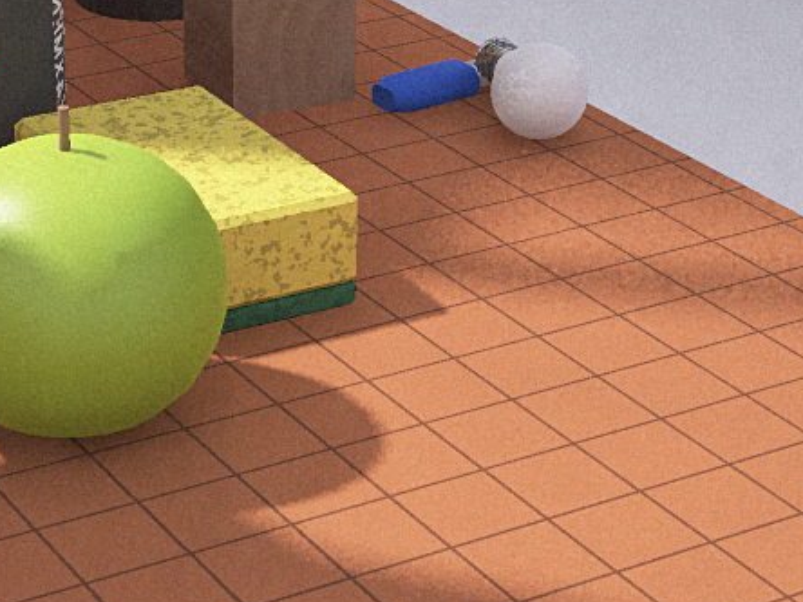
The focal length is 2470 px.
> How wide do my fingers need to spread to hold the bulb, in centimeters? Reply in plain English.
Approximately 2.7 cm.
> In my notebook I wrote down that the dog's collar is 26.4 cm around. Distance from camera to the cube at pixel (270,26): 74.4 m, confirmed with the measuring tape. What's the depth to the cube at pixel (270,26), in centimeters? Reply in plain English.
That 74.4 m doesn't fit this picture. I'd estimate 74.4 cm.
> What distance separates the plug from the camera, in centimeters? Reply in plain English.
About 75.3 cm from the camera.
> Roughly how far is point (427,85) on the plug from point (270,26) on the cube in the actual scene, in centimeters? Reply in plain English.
Around 5.2 cm, point to point.
